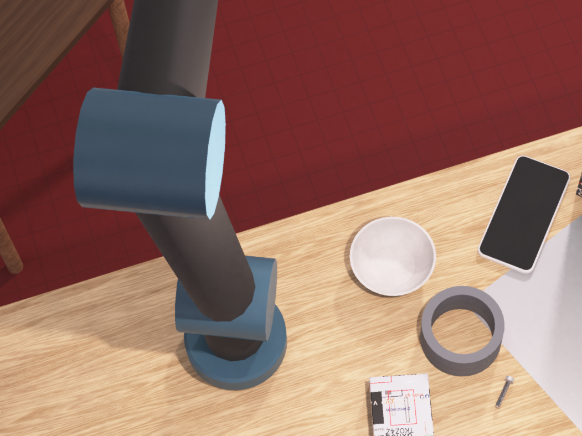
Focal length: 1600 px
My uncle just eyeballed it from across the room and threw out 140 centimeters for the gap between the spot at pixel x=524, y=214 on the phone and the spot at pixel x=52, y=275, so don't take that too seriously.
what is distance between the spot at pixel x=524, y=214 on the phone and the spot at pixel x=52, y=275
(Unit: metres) Around 1.15 m.
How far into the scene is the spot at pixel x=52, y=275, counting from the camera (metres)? Around 2.89 m.
